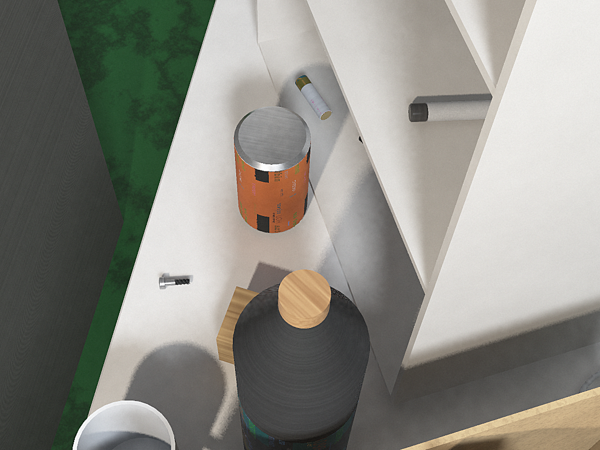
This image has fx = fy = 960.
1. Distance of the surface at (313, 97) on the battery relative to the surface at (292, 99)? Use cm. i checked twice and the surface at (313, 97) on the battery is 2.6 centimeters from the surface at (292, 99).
2.6 centimeters.
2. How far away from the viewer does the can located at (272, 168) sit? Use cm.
Approximately 80 centimeters.
